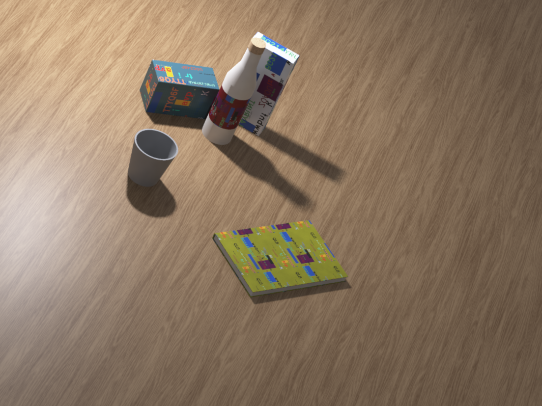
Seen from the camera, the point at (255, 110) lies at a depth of 3.4 meters.
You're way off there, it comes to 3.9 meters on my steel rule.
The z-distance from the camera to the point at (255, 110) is 3.9 meters.
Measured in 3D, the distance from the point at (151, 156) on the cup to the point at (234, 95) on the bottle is 0.3 meters.
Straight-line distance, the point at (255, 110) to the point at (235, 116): 0.1 meters.
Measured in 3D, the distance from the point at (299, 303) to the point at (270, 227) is 0.2 meters.
